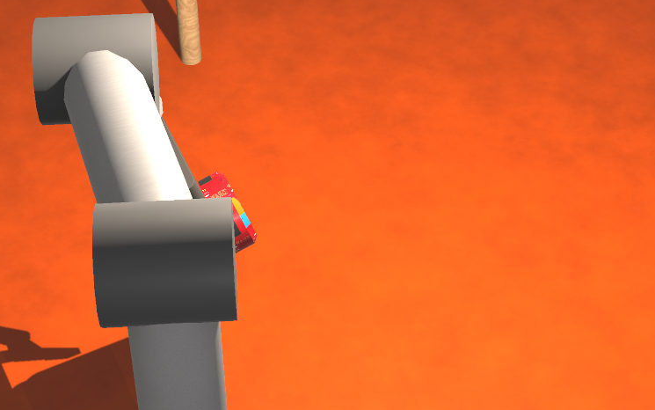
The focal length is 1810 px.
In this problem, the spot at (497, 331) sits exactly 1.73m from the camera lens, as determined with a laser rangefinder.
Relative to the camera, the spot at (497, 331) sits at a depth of 1.73m.
